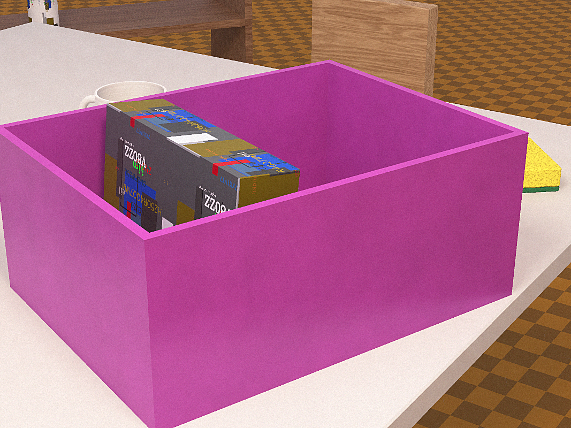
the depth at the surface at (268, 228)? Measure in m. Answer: 0.813 m
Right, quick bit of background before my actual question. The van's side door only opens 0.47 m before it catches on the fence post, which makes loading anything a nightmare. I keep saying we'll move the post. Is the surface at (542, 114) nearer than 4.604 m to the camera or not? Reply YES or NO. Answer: YES
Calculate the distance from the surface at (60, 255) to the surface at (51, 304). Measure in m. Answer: 0.07 m
